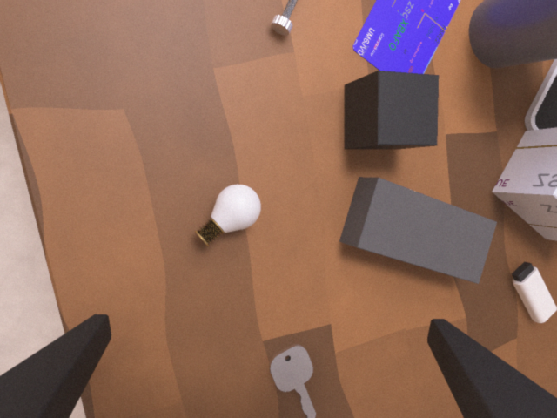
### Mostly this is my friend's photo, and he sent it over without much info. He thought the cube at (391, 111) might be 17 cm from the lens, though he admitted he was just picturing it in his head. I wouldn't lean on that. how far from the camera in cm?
approximately 22.5 cm

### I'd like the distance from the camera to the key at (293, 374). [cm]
approximately 26 cm

